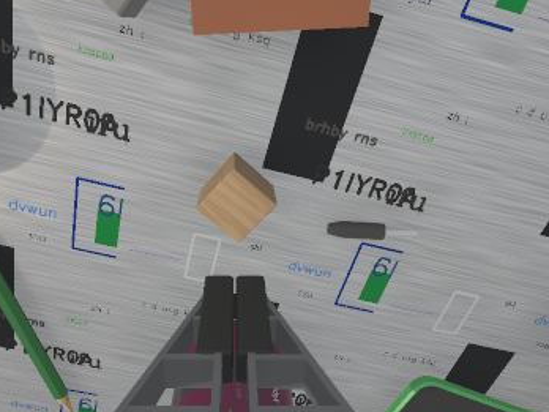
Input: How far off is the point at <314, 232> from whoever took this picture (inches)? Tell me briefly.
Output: Seen from the camera, the point at <314, 232> lies at a depth of 8.7 inches.
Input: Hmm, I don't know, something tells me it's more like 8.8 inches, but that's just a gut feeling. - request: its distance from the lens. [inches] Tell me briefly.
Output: In camera coordinates, the point at <314, 232> has a depth of 8.7 inches.
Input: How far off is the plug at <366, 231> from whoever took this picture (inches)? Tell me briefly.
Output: The plug at <366, 231> sits 8.4 inches from the camera.
